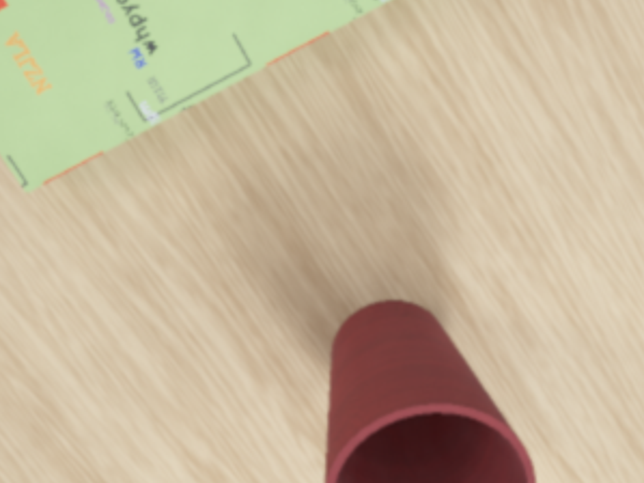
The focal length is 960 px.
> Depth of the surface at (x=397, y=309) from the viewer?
0.4 m
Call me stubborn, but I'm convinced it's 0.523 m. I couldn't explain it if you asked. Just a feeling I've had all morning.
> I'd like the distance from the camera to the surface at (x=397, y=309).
0.4 m
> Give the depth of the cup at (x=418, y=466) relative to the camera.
0.393 m
